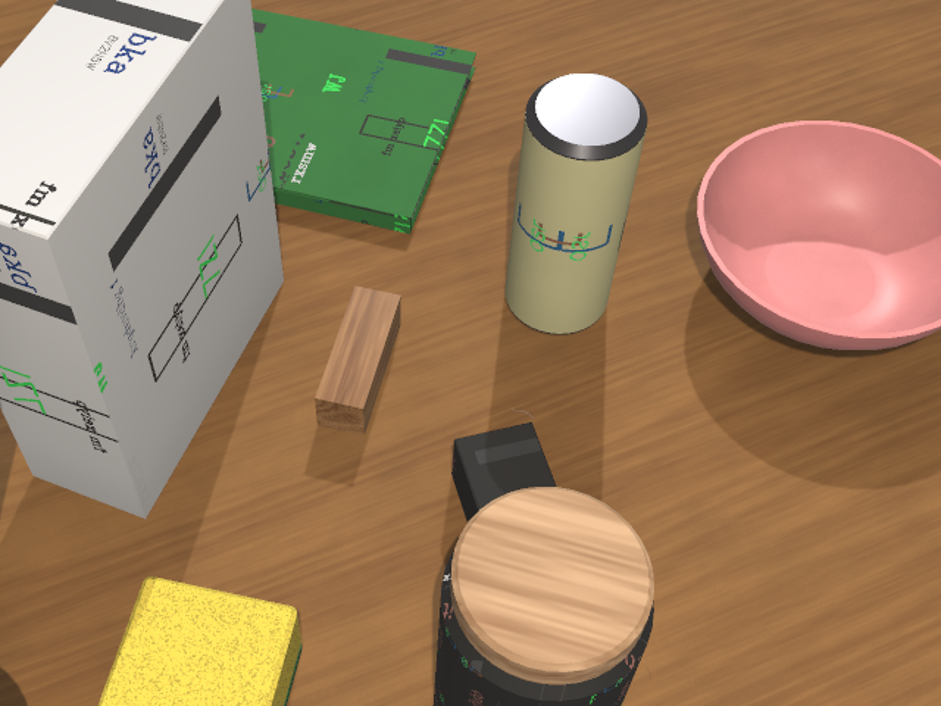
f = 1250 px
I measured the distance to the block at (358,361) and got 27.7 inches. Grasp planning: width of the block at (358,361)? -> 1.2 inches
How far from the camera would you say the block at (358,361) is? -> 27.7 inches
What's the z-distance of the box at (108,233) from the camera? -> 21.1 inches
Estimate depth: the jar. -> 18.4 inches
